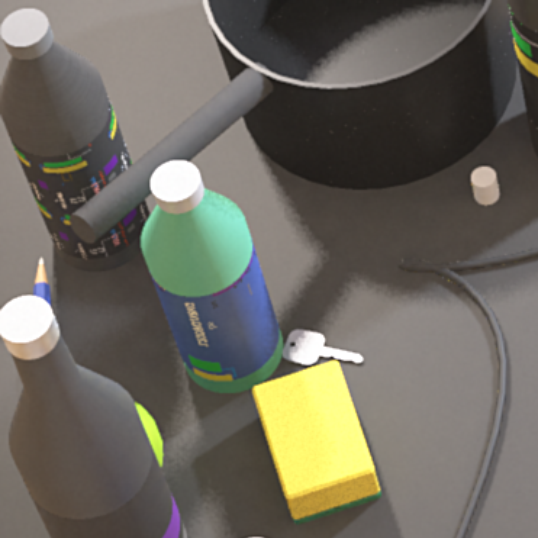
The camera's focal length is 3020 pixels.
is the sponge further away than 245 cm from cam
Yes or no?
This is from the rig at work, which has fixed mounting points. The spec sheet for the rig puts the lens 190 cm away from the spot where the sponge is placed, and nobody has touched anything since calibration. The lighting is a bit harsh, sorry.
No.
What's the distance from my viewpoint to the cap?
201 cm from the camera.
